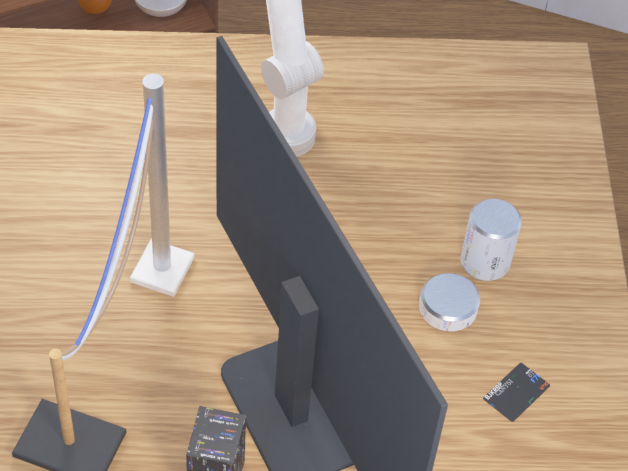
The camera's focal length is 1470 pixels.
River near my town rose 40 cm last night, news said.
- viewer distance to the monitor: 181 cm
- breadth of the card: 5 cm
